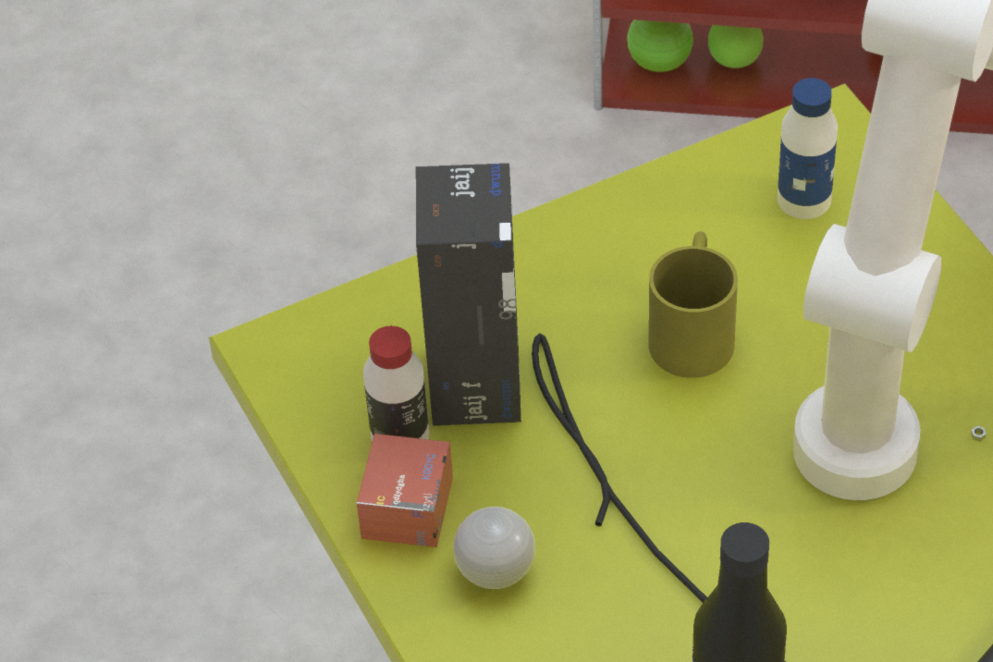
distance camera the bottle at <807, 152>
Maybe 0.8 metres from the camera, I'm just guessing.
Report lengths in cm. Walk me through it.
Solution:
True span: about 4.2 cm
Opposite edges: (781, 146), (835, 150)
Span in the image = sqrt((835 - 781)^2 + (150 - 146)^2) = 54 px
Focal length: about 2640 px
Depth = focal length * true span / span in the image = 2640 * 4.2 / 54 = 205.3 cm
